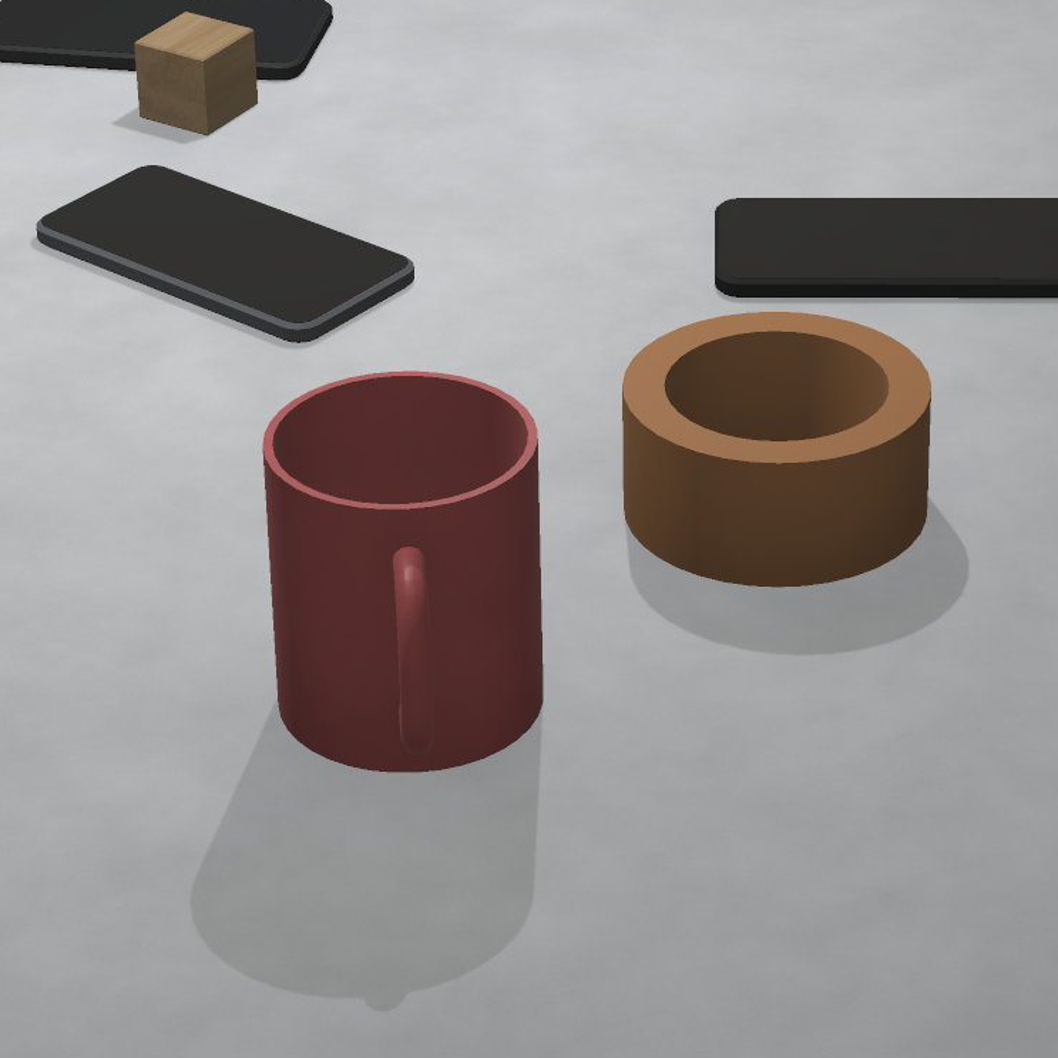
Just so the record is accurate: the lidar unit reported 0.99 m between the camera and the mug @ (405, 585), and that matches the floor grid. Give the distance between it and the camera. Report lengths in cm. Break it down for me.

Depth = 99.0 cm, as given
No estimate is needed, so the answer is 99.0 cm.
